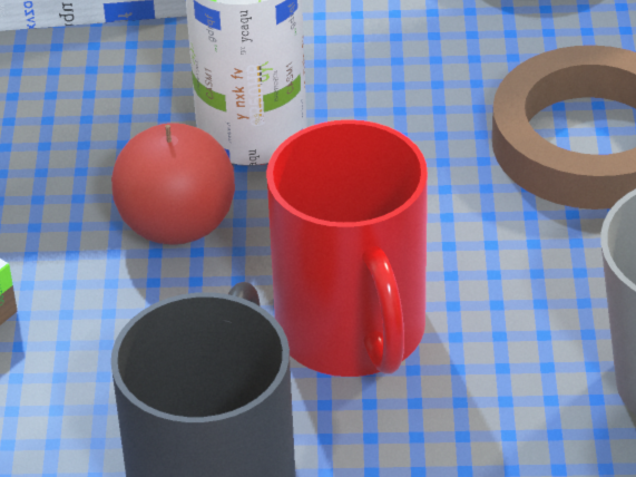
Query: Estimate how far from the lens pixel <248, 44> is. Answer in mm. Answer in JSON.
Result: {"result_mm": 1156}
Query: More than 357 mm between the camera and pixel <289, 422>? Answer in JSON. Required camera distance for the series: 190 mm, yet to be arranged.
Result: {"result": true}
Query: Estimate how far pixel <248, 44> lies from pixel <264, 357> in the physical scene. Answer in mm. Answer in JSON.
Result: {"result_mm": 206}
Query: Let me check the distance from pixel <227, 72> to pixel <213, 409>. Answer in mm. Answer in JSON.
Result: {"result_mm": 200}
